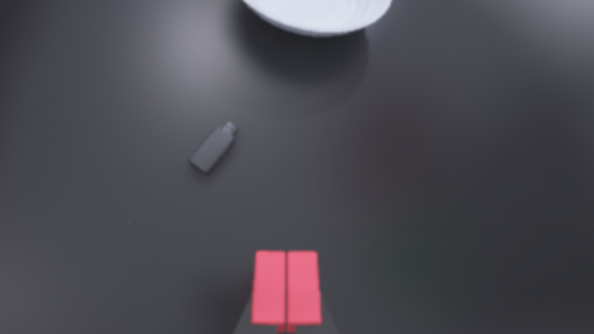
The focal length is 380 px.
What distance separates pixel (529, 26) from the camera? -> Roughly 31 cm.
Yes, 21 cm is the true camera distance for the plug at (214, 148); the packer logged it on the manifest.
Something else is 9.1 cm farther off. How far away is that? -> 30.1 cm.
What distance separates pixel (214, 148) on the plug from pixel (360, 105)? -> Roughly 10 cm.
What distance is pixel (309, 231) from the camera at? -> Roughly 21.2 cm.
